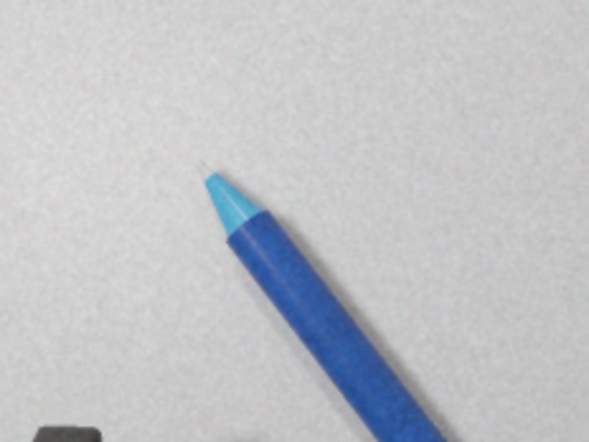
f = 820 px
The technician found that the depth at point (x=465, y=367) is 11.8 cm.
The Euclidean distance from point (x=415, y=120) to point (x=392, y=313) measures 2.9 cm.
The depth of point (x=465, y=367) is 11.8 cm.
